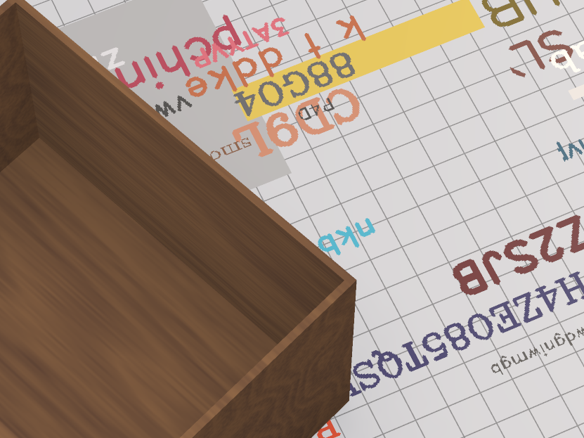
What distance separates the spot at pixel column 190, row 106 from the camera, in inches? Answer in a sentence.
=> The distance between the lens and the spot at pixel column 190, row 106 is 31.1 in.
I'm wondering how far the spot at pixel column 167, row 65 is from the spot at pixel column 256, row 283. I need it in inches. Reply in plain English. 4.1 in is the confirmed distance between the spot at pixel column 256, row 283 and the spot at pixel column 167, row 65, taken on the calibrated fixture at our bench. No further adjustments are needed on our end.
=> Straight-line distance, the spot at pixel column 256, row 283 to the spot at pixel column 167, row 65: 4.1 in.
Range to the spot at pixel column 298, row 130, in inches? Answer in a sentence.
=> Seen from the camera, the spot at pixel column 298, row 130 lies at a depth of 30.9 in.
